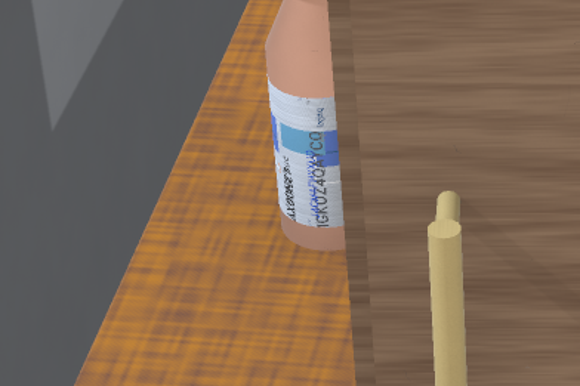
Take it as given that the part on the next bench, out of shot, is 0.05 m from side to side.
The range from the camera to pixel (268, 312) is 1.169 m.
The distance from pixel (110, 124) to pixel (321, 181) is 0.365 m.
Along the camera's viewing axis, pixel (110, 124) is 1.521 m out.
